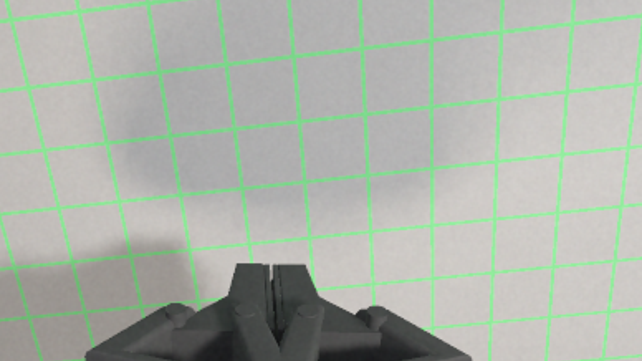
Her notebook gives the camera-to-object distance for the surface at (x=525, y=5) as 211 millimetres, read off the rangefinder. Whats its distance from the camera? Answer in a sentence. I'll go with the given 211 millimetres.
